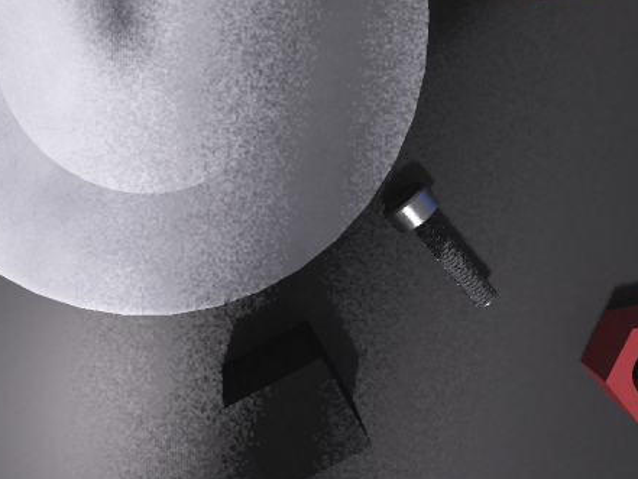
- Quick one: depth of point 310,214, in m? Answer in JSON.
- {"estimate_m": 0.223}
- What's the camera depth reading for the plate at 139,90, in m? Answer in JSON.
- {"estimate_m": 0.218}
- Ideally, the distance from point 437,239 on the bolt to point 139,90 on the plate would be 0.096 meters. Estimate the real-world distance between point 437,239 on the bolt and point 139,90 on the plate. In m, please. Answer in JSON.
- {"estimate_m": 0.1}
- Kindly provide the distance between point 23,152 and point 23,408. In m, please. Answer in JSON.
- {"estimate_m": 0.087}
